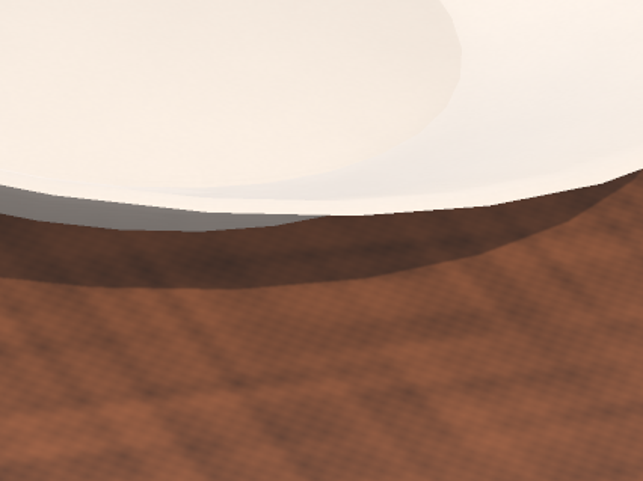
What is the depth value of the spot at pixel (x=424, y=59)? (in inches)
16.8

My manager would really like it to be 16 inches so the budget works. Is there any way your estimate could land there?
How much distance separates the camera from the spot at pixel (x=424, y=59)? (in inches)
16.8

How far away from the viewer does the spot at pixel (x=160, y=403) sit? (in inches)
13.8

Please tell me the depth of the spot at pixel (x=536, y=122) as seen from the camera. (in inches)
15.9

